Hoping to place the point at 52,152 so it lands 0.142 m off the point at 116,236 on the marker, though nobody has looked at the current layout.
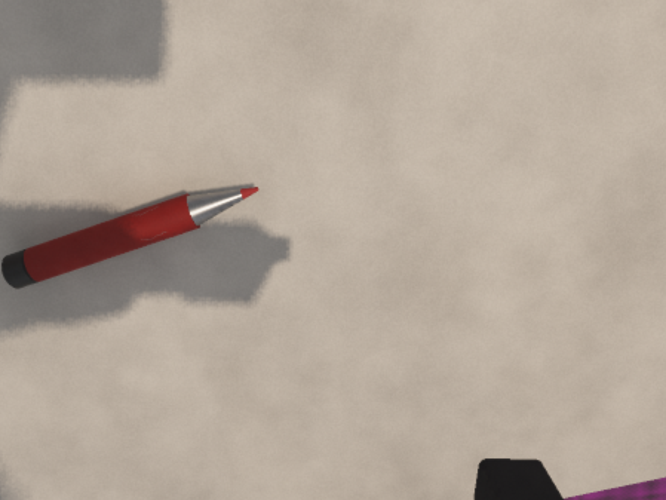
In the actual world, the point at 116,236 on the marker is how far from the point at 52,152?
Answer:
~0.038 m
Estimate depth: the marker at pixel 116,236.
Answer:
~0.195 m
